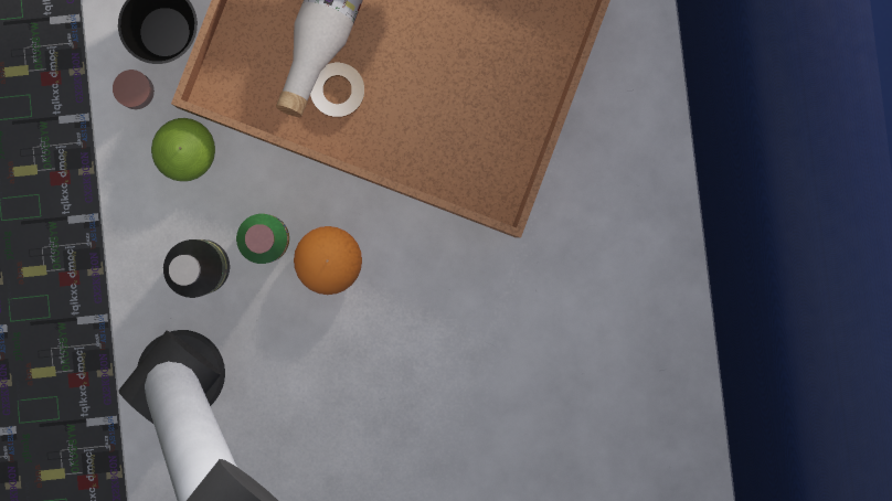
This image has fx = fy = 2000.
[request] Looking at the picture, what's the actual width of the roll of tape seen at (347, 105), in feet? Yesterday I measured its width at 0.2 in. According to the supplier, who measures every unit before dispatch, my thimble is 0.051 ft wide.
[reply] 0.2 in can't be right. It looks like about 0.2 ft.
